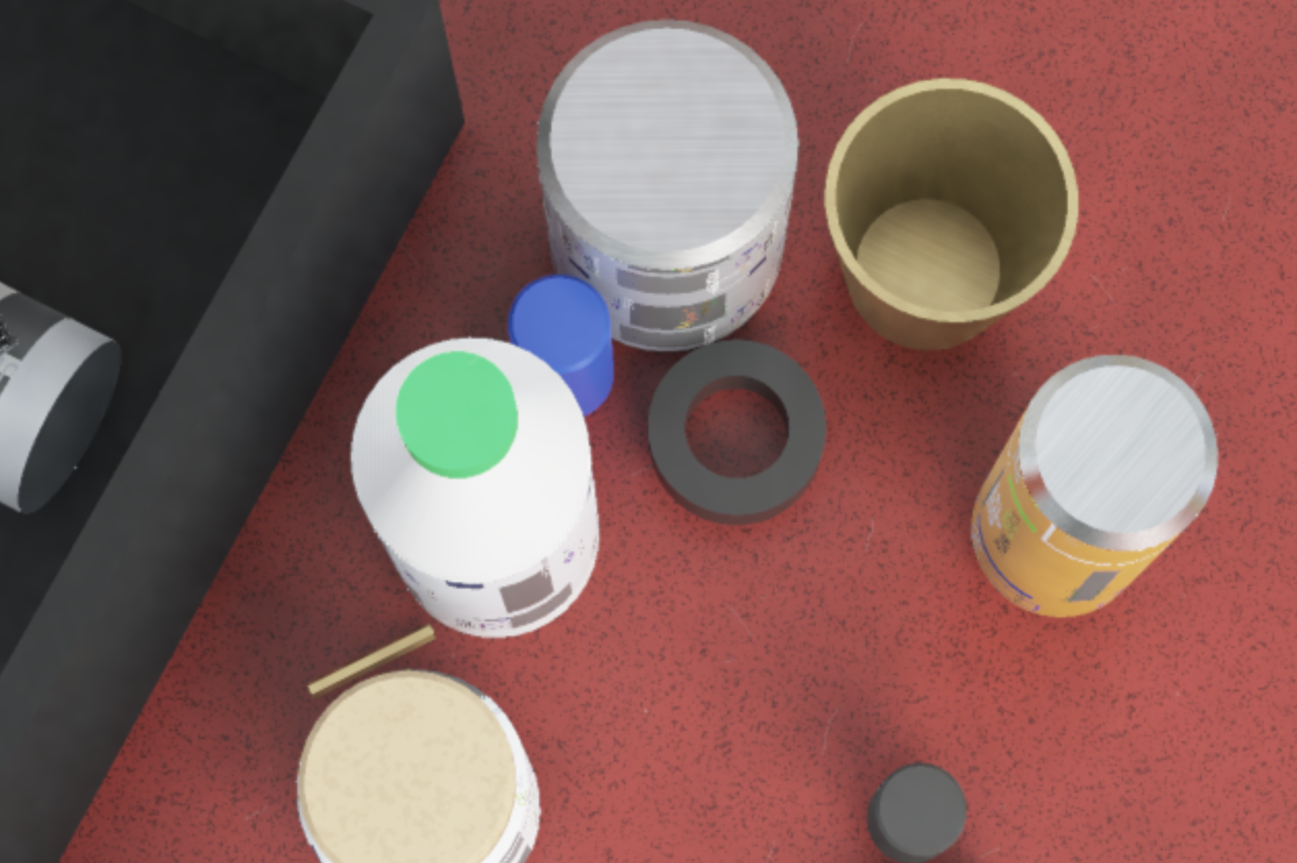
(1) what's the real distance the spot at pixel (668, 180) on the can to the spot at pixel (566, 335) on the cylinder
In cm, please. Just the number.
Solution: 6.1
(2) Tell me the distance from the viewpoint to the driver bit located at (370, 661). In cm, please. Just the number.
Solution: 89
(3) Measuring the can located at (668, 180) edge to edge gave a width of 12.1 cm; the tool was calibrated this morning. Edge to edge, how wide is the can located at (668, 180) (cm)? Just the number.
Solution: 12.1
